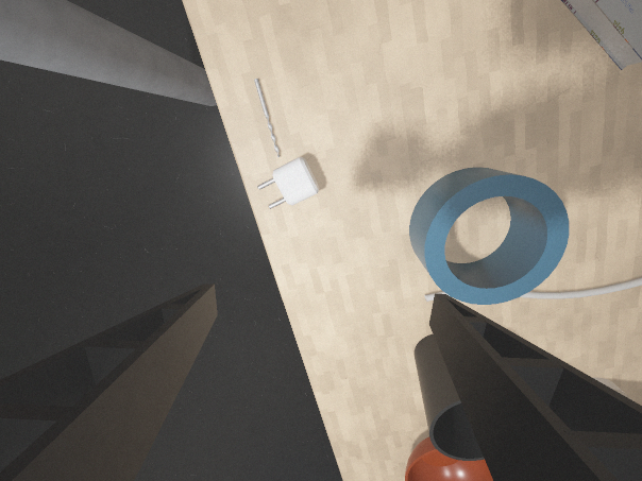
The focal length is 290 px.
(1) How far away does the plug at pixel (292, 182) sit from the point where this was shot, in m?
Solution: 0.236 m
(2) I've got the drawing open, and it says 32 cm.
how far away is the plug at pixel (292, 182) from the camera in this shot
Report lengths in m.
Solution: 0.32 m
